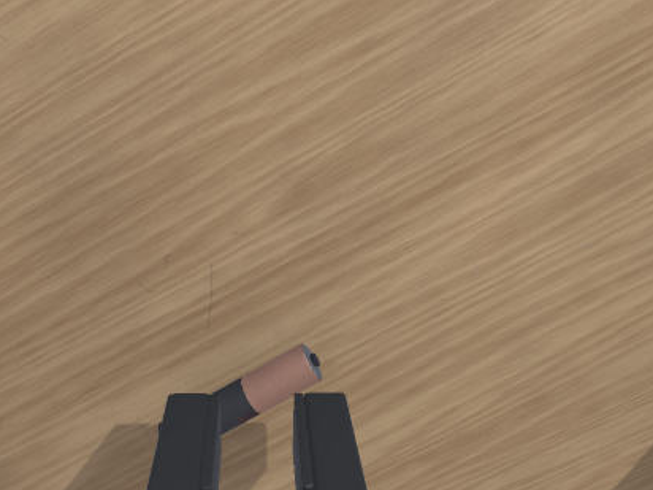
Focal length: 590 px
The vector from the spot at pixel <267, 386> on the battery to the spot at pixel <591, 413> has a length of 9cm.
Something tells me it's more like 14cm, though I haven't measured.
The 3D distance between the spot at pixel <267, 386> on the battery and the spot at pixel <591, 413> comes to 9cm.
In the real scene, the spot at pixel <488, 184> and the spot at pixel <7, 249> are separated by 12cm, point to point.
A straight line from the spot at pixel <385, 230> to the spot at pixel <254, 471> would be 8cm long.
